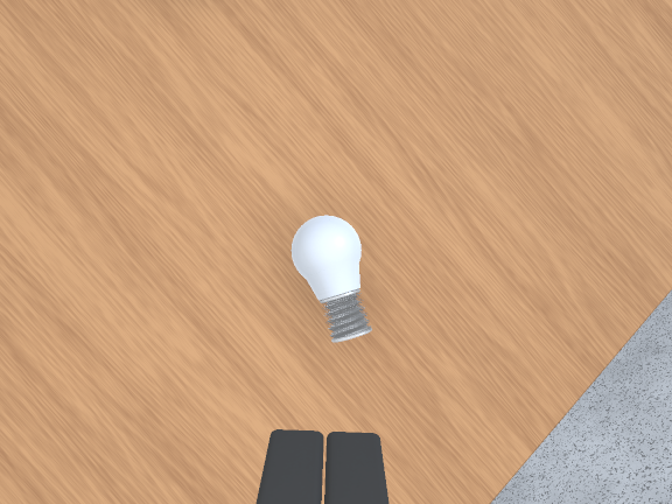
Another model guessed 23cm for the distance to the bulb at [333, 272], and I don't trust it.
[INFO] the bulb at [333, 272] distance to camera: 28.4cm
